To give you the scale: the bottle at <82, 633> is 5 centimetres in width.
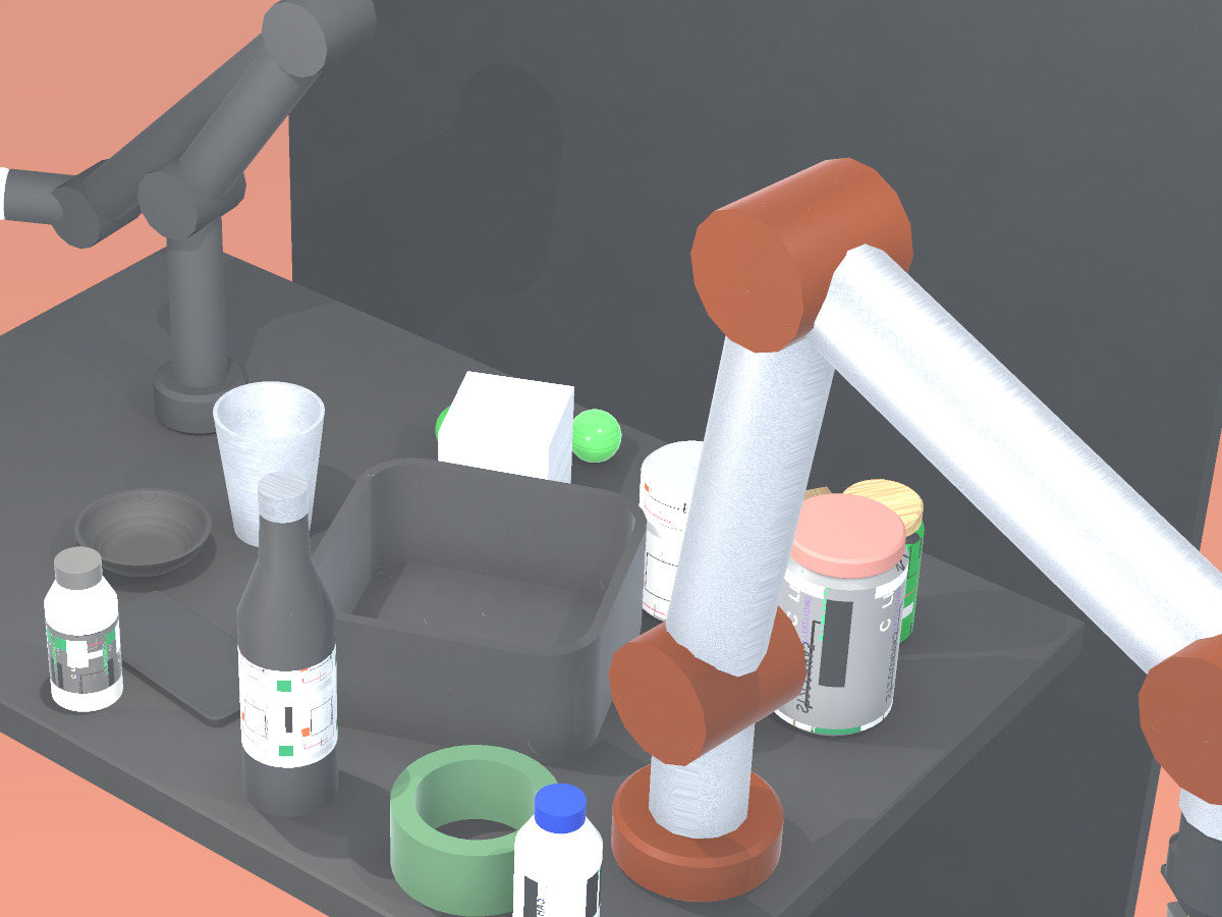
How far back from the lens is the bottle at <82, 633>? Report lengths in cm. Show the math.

Real size ≈ 5.0 cm, as given
Endpoints: (46, 632), (118, 626)
Apparent size = √((118 − 46)² + (632 − 626)²) = 72 px
Focal length ≈ 2970 px
Depth = focal length × real size / apparent size = 2970 × 5.0 / 72 = 206.2 cm
